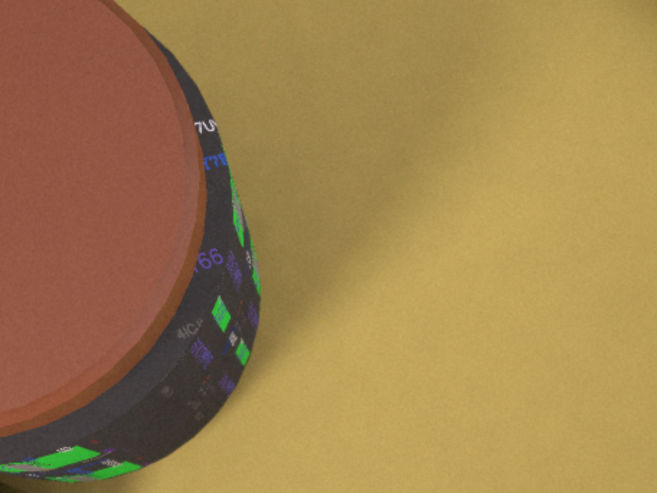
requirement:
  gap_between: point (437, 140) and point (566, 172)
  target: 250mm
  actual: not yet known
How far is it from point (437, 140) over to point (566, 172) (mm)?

Measured in 3D, the distance from point (437, 140) to point (566, 172) is 32mm.

